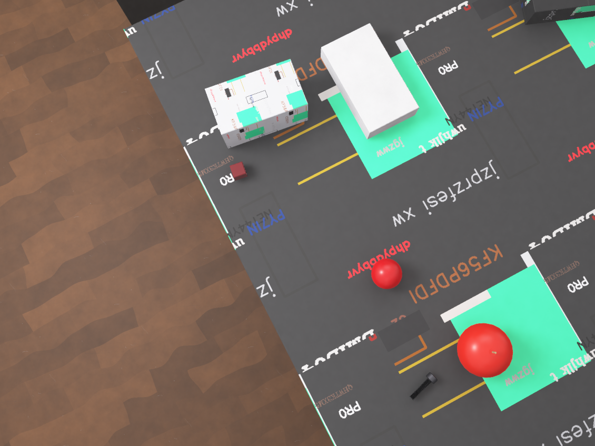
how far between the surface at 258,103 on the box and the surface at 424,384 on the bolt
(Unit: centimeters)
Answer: 45.2
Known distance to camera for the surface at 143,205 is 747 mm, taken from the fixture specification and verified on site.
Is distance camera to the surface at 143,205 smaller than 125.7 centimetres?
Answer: yes
